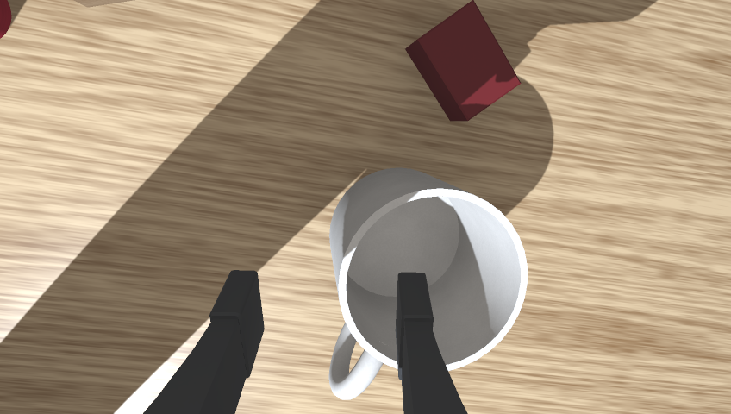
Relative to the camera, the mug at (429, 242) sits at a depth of 10.1 in.
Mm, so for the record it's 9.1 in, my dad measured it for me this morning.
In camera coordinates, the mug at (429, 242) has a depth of 9.1 in.
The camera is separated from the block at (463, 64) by 7.6 in.
